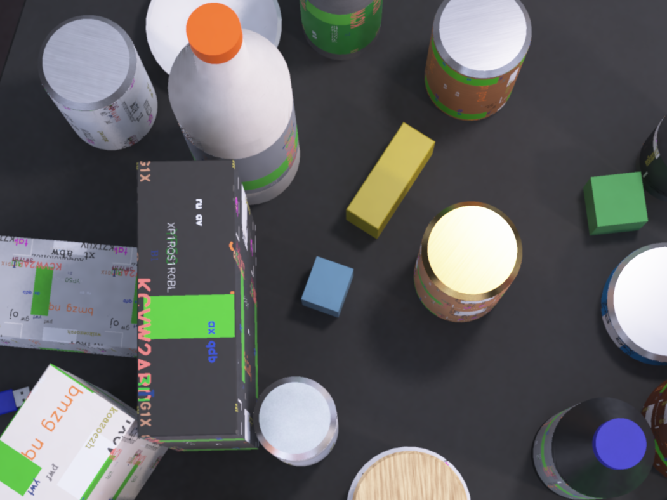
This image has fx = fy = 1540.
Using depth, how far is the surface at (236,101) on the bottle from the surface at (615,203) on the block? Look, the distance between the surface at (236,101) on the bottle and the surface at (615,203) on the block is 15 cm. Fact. 15 cm
